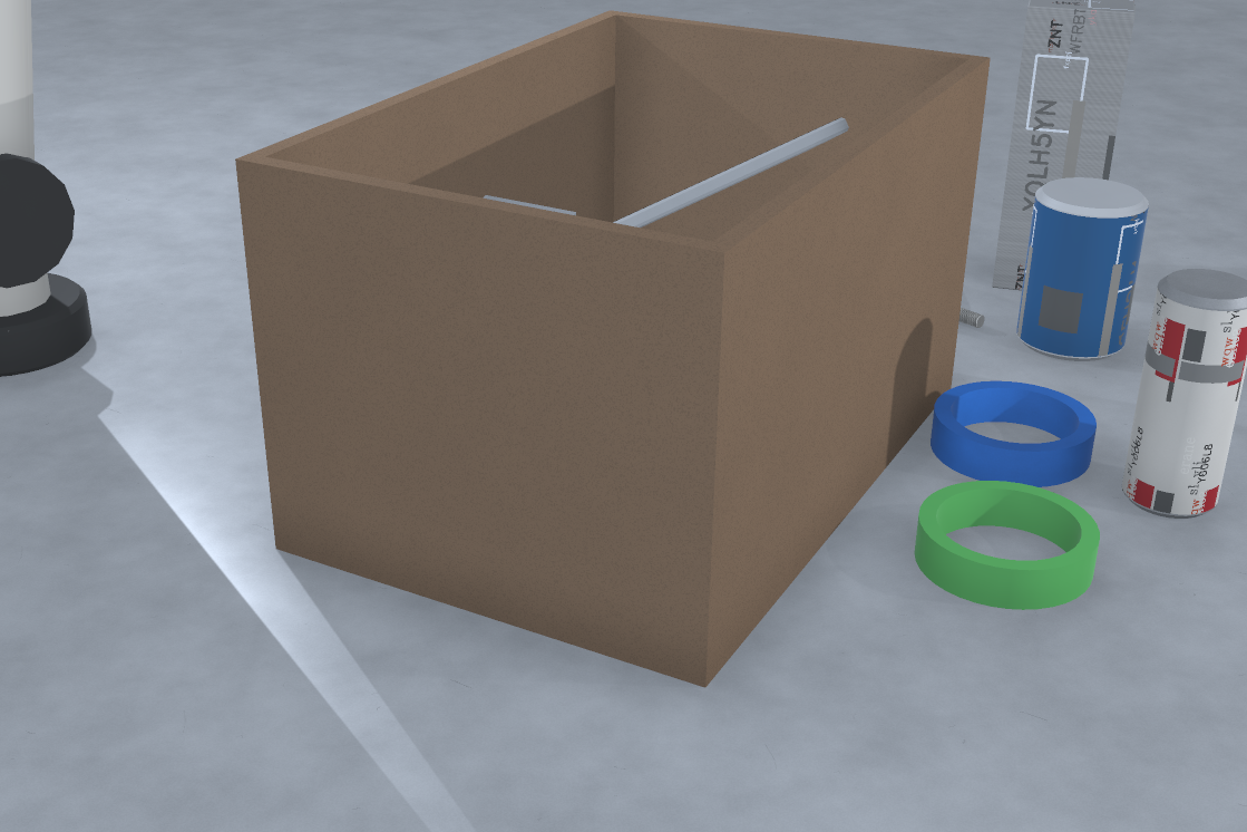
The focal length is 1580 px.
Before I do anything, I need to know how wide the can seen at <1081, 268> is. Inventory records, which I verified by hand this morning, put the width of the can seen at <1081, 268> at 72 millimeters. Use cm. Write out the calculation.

Physical size ≈ 7.2 cm, as given
There's nothing to calculate: the width is 7.2 cm.
